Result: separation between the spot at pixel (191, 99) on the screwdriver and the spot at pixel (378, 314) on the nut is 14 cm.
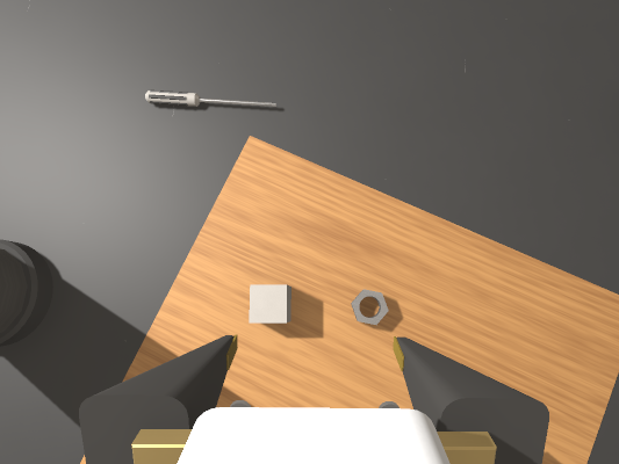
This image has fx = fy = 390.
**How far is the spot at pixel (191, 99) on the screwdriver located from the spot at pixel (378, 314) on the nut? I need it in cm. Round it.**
14

